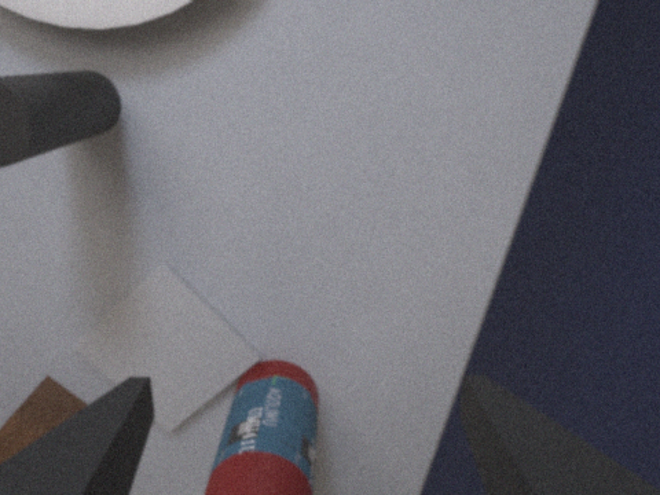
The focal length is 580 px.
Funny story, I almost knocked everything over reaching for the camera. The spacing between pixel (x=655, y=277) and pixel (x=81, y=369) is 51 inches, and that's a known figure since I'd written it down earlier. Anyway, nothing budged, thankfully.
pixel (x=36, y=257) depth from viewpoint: 13 inches
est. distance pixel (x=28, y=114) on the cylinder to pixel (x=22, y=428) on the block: 8 inches
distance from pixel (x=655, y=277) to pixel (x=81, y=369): 51 inches
